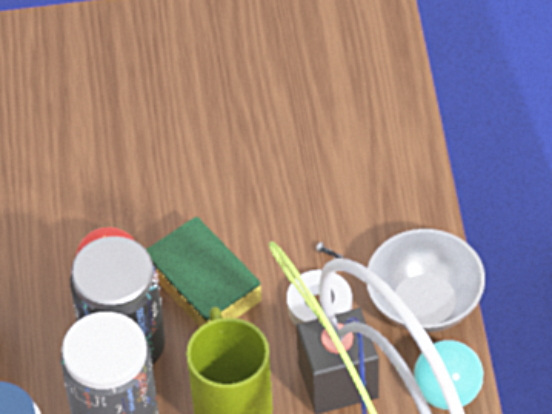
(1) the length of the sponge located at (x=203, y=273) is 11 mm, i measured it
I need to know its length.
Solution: Roughly 11 centimetres. The 11 mm figure must have the wrong number or unit.
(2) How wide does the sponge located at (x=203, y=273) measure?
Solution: 8 centimetres
